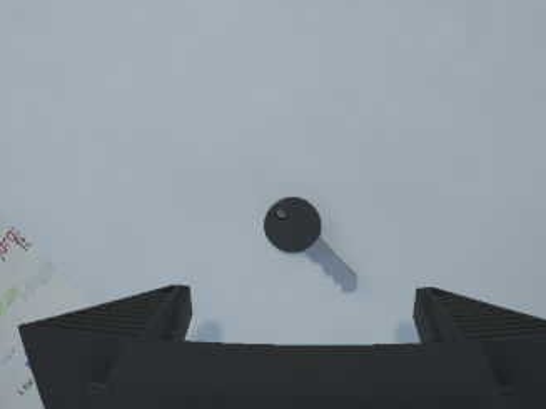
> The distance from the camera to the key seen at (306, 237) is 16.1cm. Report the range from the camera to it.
The camera depth at the key seen at (306, 237) is 16.1cm.
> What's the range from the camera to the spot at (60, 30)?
The camera sees the spot at (60, 30) at a depth of 14.8cm.
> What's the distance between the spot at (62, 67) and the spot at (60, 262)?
The vector from the spot at (62, 67) to the spot at (60, 262) has a length of 6.6cm.
